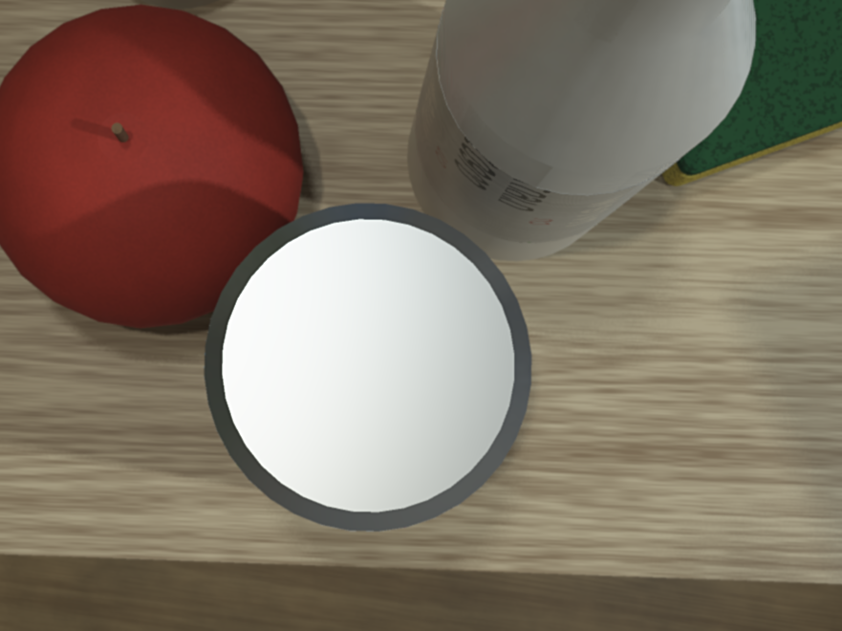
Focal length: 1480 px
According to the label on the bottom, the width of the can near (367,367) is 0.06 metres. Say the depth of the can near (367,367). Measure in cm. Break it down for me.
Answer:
Physical size: about 6.0 cm (your figure)
Edge pixels: (205, 367), (530, 367)
Size in the image = 530 - 205 = 325 px
Distance = focal length * physical size / size in the image = 1480 * 6.0 / 325 = 27.3 cm
